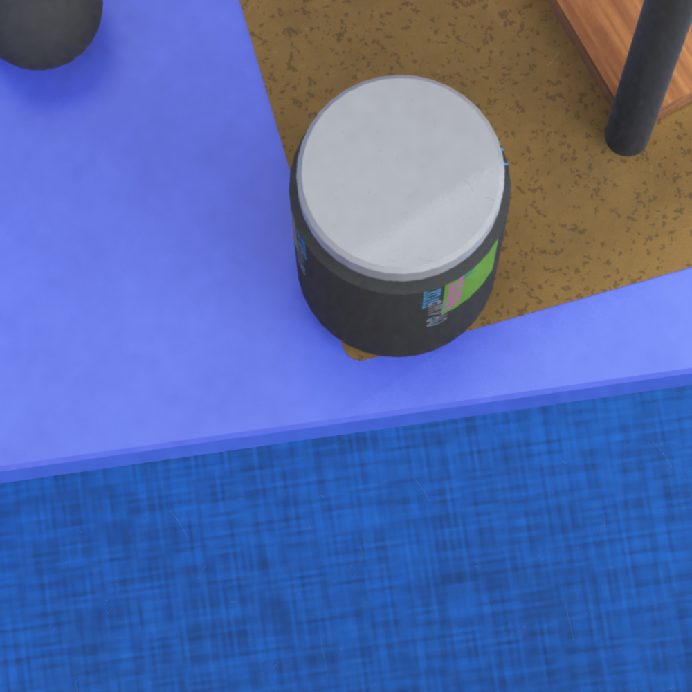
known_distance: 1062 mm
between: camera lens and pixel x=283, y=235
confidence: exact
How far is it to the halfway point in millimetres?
531 mm
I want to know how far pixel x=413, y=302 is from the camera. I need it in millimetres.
Roughly 953 mm
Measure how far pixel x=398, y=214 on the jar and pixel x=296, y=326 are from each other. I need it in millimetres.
Roughly 140 mm
